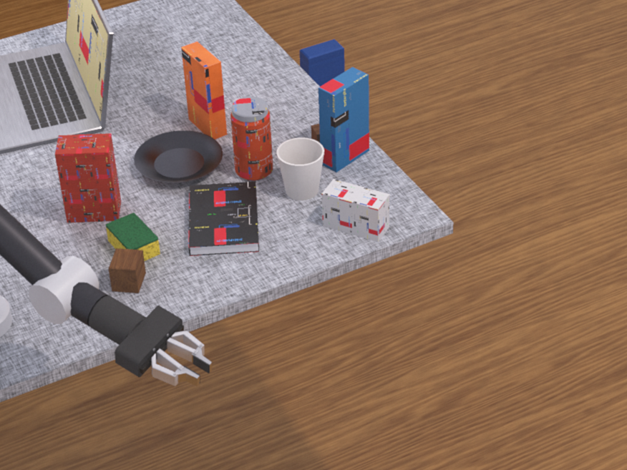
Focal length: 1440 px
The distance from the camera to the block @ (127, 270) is 2.46 m.
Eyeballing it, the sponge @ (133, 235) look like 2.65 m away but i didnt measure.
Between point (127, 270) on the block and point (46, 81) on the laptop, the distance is 0.7 m.
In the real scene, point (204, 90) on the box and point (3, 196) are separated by 0.43 m, point to point.
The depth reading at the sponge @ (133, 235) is 2.56 m.
